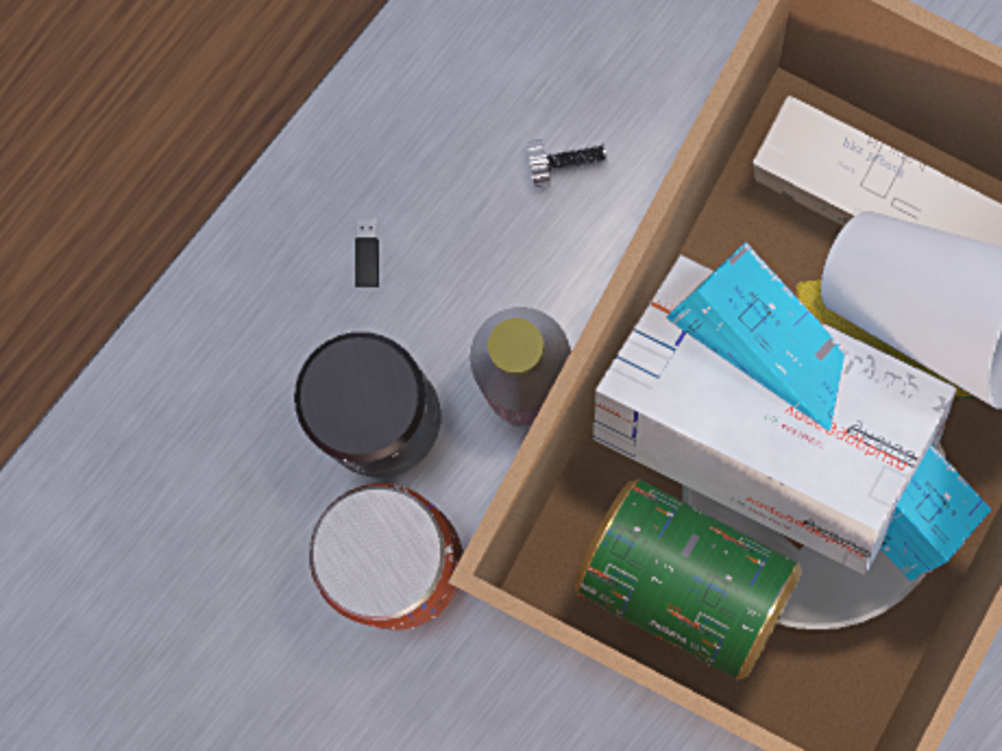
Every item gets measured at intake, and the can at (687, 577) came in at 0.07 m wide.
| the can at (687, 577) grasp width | 0.07 m |
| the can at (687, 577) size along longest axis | 0.11 m |
